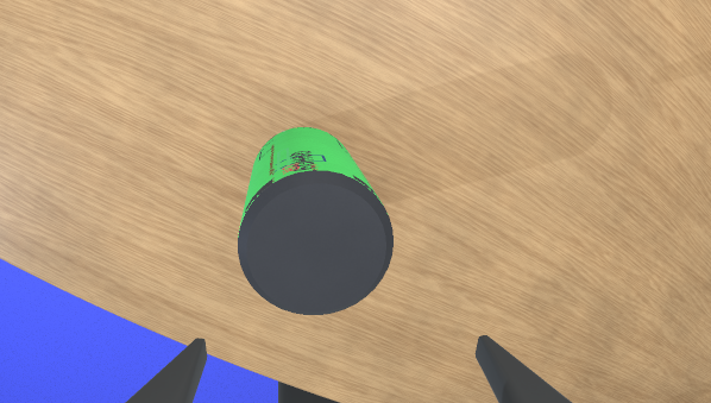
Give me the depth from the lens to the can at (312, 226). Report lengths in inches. 7.5
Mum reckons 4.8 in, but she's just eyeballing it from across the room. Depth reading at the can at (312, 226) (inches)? 7.5
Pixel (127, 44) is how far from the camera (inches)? 10.5
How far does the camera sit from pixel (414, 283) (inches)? 13.7
